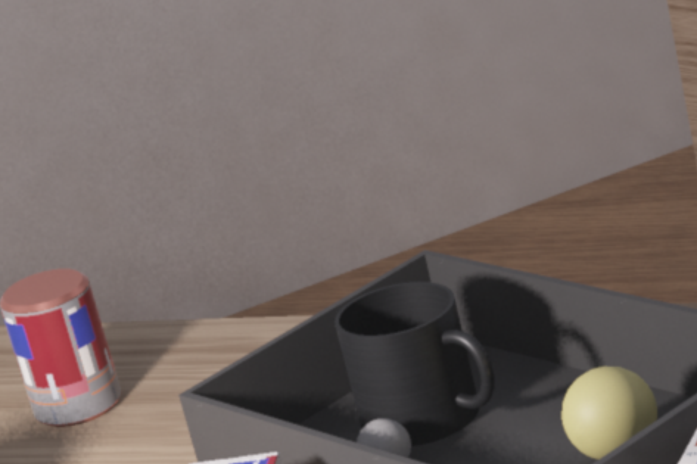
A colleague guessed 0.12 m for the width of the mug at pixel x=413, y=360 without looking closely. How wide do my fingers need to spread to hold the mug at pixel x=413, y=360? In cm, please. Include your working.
Depth ≈ 203.4 cm
Edges: (350, 378), (480, 346)
Span in pixels = √((480 − 350)² + (378 − 346)²) = 134 px
Focal length ≈ 2770 px
Real span = depth × span in pixels / focal length = 203.4 × 134 / 2770 = 9.8 cm
